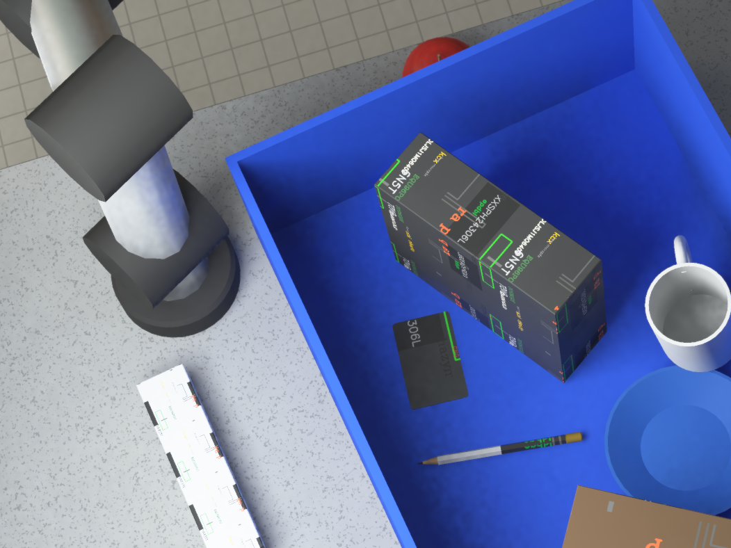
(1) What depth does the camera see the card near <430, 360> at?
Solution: 7.1ft
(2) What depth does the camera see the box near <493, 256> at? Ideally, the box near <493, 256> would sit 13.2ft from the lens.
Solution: 6.6ft
